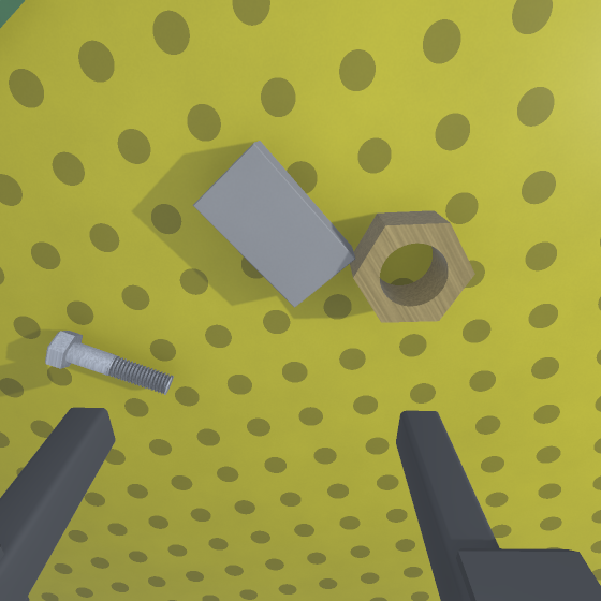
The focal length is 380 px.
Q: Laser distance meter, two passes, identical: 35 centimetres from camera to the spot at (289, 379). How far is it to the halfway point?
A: 17.5 centimetres
